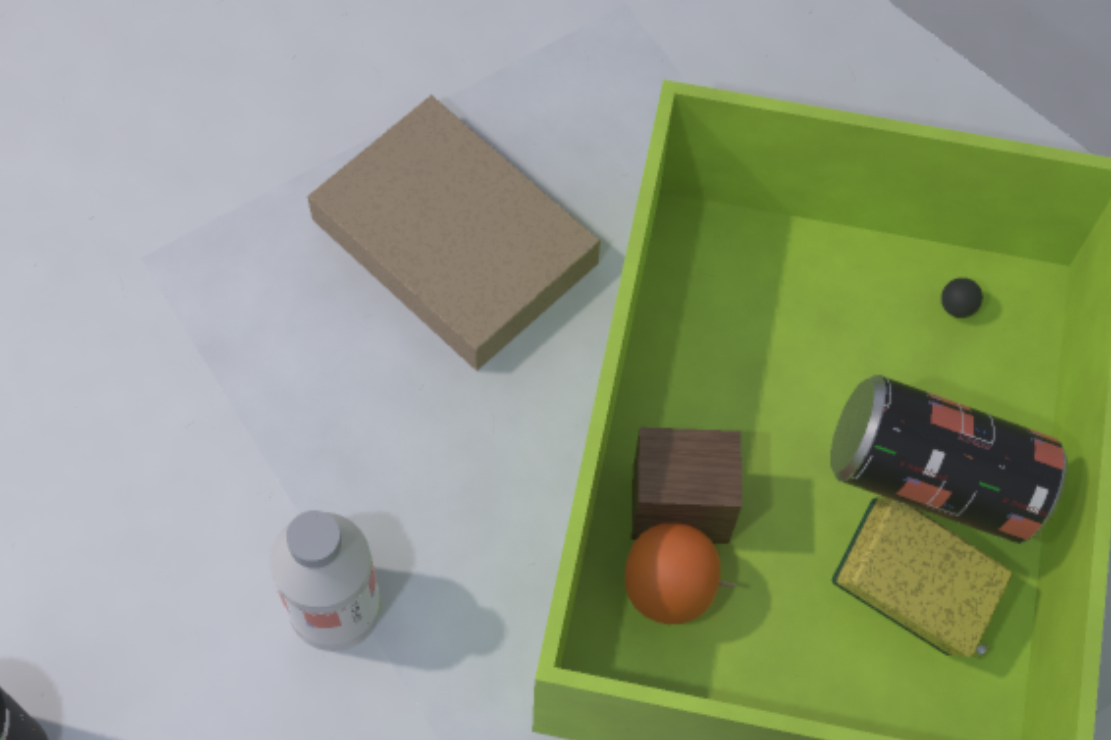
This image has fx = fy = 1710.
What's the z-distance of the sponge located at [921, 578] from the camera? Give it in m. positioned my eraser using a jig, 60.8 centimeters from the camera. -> About 1.017 meters
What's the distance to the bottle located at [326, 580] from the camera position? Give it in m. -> About 0.972 meters
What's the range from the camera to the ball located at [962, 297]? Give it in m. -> About 1.124 meters
